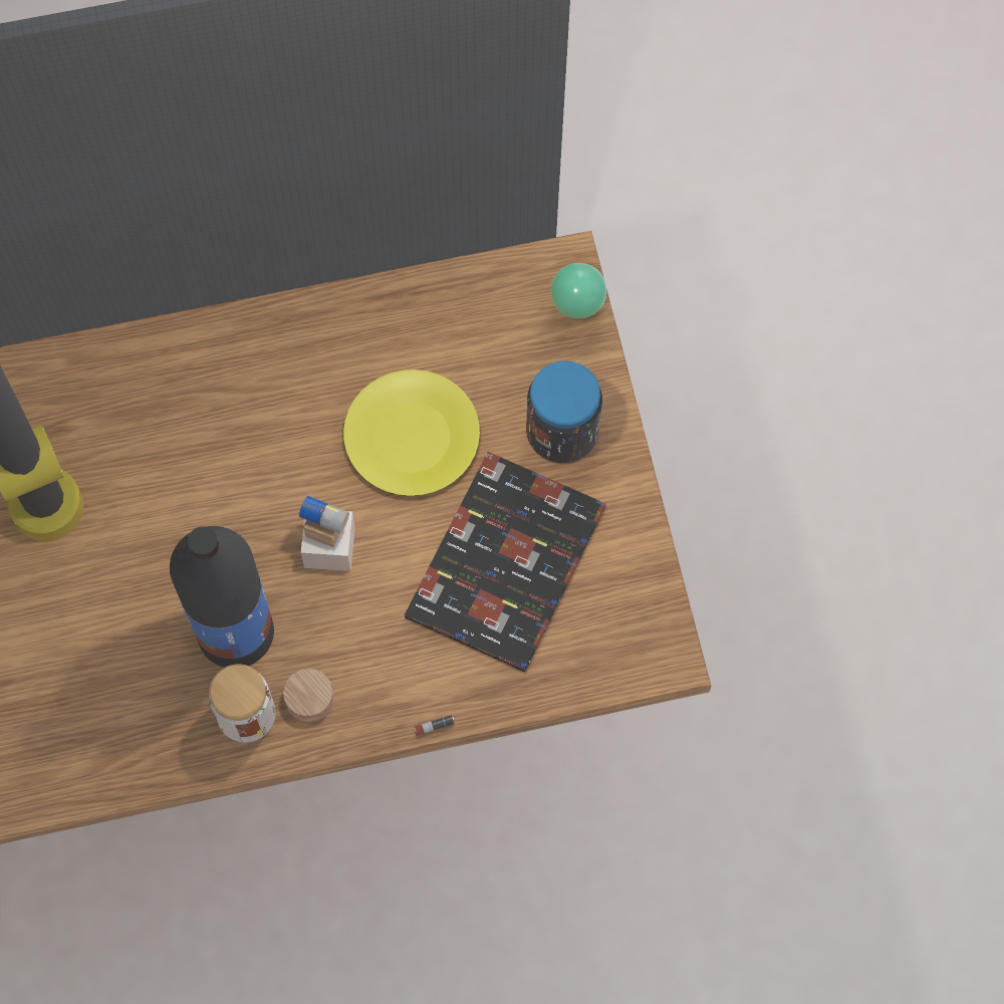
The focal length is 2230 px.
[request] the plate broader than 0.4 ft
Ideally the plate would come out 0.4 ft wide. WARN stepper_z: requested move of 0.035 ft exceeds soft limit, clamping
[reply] Yes
